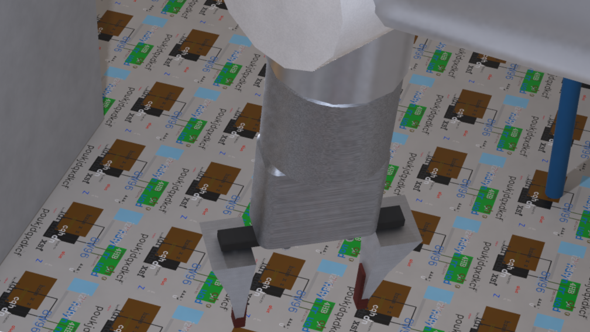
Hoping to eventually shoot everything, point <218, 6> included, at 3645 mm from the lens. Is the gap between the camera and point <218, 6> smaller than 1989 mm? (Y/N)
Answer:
N
